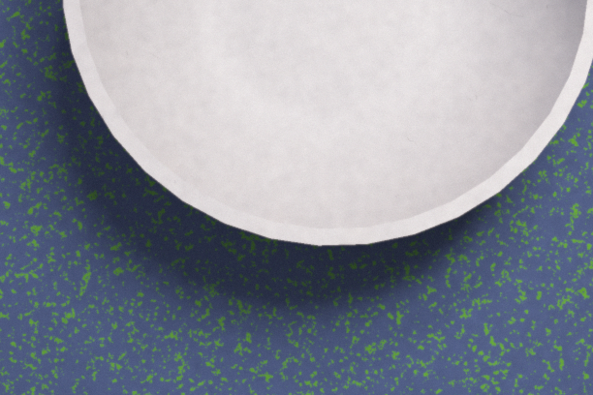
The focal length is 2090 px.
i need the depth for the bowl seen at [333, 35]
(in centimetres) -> 40.6 cm
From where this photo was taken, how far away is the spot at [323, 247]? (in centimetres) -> 40.4 cm
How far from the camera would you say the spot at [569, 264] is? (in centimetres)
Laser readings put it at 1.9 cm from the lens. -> It looks closer to 40.3 cm, so I'd double-check that 1.9 cm.
